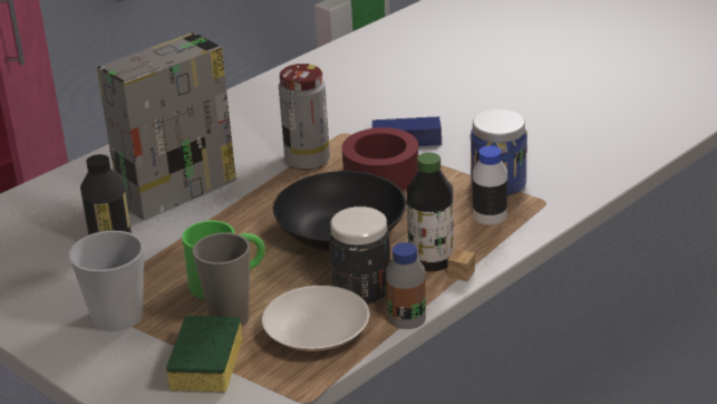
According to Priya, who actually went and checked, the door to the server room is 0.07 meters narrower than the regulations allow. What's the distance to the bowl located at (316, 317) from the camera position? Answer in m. 1.87
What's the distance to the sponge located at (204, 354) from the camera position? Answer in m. 1.76
